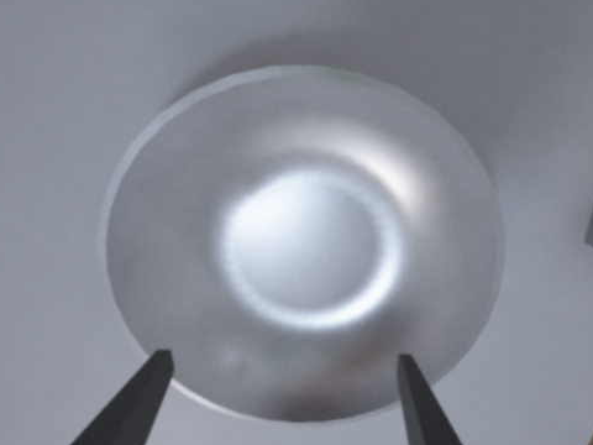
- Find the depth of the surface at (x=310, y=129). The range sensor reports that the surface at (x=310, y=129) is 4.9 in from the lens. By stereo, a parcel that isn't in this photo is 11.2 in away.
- 4.9 in
